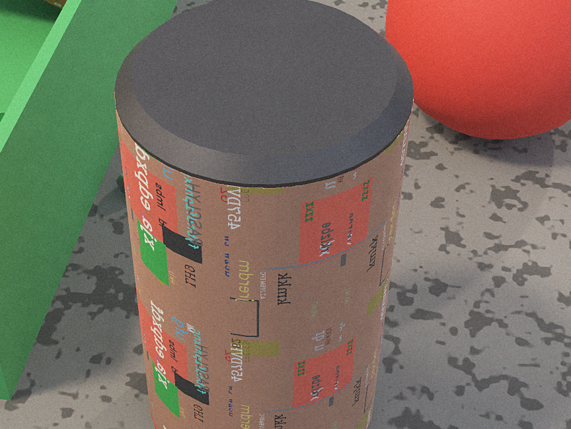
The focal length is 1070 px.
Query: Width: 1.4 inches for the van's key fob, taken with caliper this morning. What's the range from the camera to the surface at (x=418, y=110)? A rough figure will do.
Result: 17 inches
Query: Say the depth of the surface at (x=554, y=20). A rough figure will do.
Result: 14 inches
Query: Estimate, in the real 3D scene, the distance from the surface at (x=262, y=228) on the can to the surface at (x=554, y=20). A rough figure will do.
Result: 7 inches
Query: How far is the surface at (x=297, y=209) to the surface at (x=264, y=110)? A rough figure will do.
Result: 1 inch
